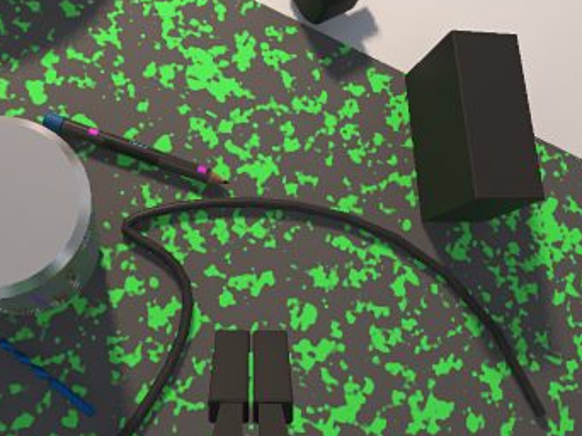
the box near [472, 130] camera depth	13.7 in
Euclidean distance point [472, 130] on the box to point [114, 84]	8.3 in
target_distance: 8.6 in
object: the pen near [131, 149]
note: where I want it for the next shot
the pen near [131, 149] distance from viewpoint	13.9 in
